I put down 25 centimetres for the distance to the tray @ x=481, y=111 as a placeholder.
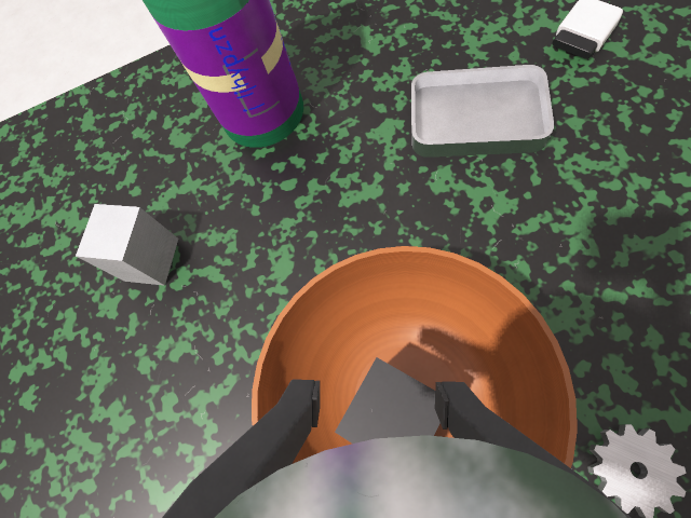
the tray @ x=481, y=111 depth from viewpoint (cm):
32
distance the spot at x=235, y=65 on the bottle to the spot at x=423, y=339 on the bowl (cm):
20
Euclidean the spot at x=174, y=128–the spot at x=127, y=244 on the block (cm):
13
